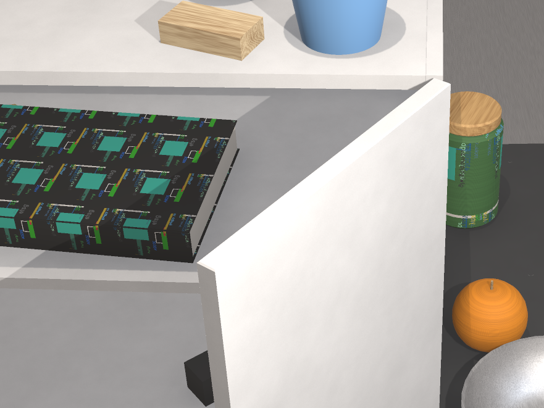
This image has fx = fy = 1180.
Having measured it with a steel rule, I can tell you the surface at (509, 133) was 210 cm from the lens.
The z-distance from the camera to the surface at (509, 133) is 210 cm.
